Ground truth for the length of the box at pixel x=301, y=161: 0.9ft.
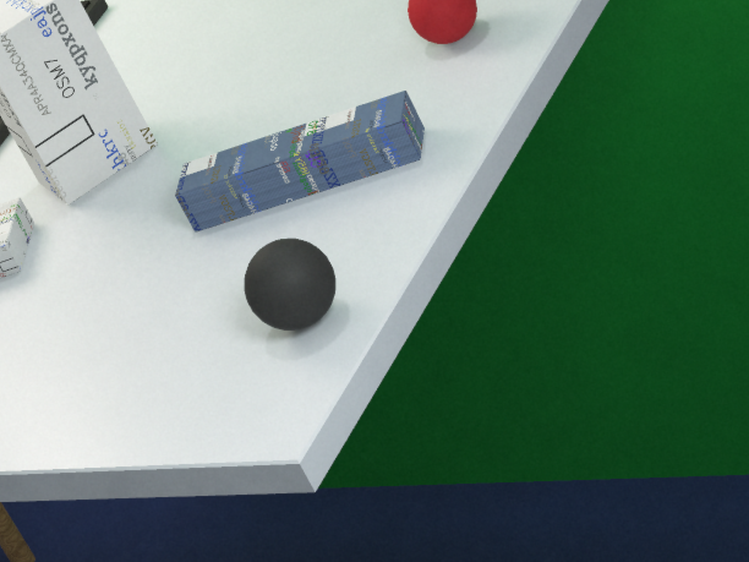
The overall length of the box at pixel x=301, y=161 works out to 0.9ft.
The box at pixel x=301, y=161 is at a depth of 10ft.
